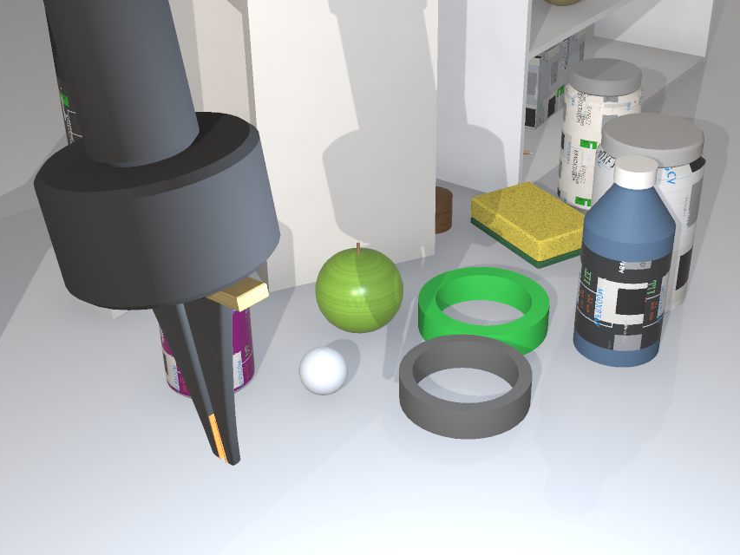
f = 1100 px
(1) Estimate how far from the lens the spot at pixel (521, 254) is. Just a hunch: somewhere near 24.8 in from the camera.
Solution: 38.2 in
